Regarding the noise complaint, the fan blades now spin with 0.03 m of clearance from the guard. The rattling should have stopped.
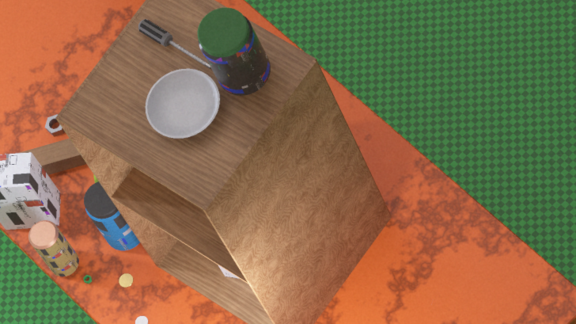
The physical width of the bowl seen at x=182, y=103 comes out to 0.11 m.
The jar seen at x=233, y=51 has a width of 0.08 m.
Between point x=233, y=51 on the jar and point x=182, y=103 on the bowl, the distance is 0.18 m.
